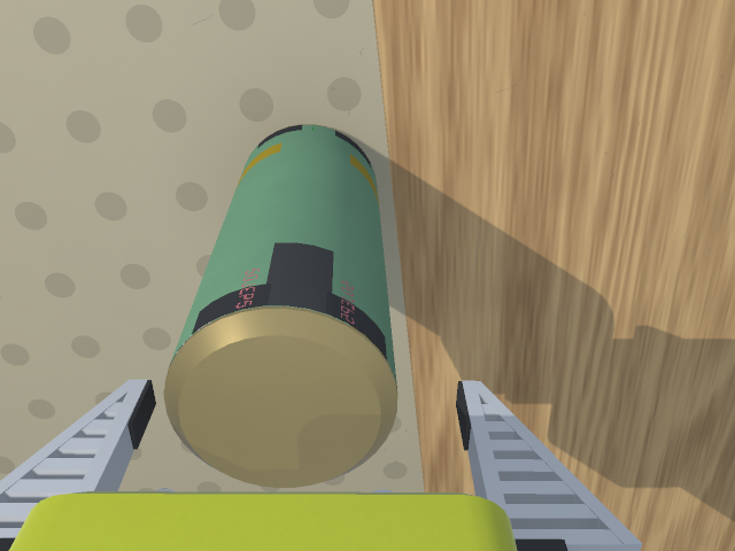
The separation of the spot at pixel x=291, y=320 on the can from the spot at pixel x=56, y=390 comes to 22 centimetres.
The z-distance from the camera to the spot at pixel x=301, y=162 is 21 centimetres.
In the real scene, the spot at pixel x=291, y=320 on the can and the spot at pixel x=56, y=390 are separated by 22 centimetres, point to point.
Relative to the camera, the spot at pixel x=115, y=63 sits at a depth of 23 centimetres.
